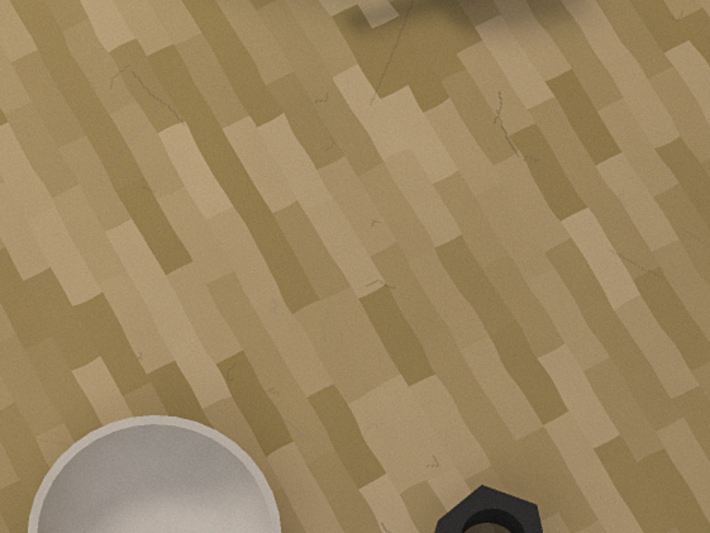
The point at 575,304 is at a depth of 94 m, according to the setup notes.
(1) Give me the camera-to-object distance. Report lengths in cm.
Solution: I think there's been a mix-up: it looks like 94 cm, not 94 m.
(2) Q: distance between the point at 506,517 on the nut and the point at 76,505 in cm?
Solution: 13.7 cm
